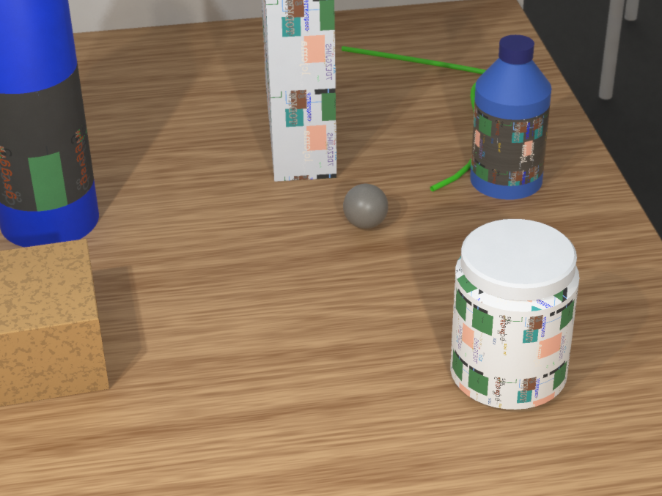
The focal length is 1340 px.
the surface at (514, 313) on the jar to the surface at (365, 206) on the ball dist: 256 mm
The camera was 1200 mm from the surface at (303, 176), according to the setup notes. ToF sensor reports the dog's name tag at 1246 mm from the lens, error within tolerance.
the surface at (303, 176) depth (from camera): 1200 mm
